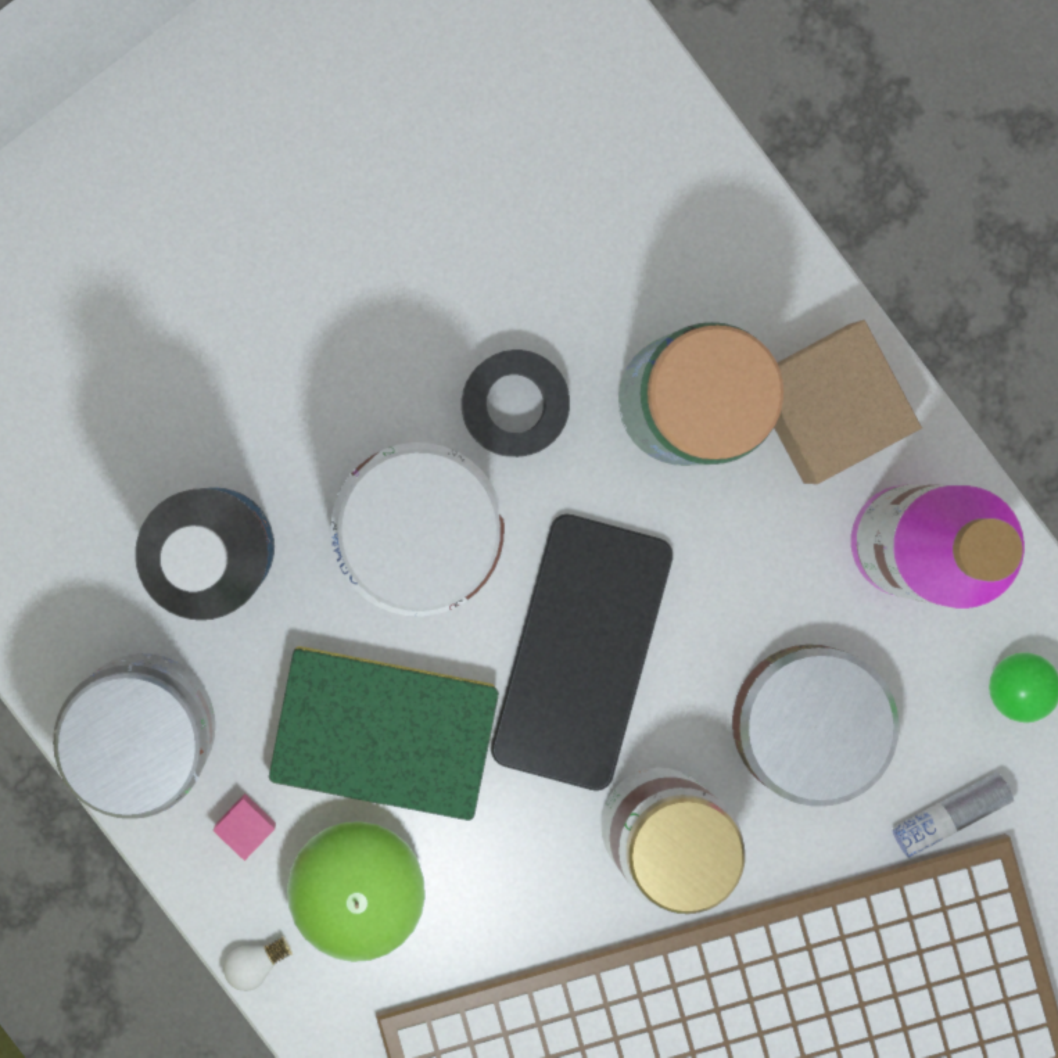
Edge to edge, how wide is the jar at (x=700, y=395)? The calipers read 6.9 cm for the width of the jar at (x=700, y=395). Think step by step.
Physical span ≈ 6.9 cm (given)
Answer: 6.9 cm
